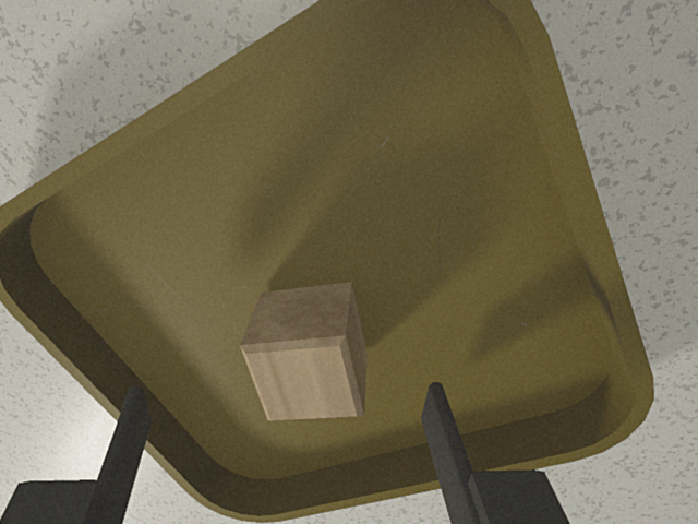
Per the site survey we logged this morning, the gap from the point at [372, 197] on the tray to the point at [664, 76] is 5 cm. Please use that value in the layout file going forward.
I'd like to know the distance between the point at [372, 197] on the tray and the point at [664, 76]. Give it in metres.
0.05 m

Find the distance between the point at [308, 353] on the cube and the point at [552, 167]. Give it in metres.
0.053 m

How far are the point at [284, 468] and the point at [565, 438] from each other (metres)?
0.073 m

